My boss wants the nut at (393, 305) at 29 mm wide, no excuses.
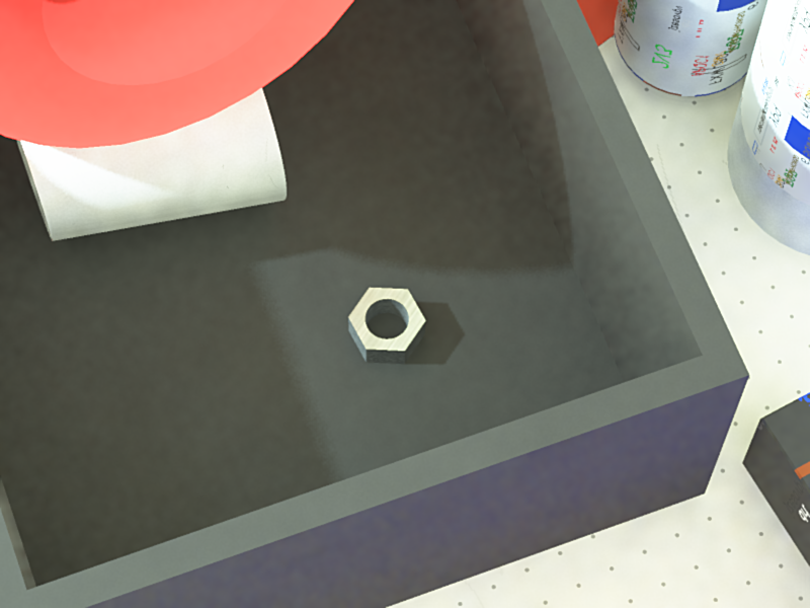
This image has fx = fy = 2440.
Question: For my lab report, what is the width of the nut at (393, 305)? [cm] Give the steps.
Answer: Distance ≈ 93.2 cm
Endpoints: (348, 325), (424, 325)
Size in the image = 424 - 348 = 76 px
True size = distance · size in the image / focal length = 93.2 · 76 / 2440 = 2.9 cm
